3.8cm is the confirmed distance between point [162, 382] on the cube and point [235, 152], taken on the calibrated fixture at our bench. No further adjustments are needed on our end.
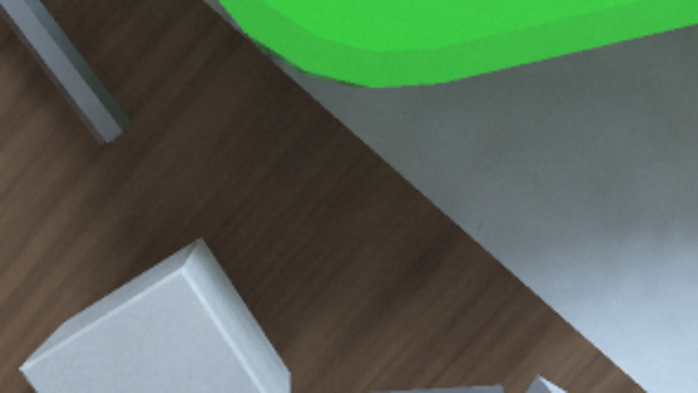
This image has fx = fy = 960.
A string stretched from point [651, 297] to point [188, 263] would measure 7.3cm.
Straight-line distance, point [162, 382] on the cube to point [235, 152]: 3.8cm.
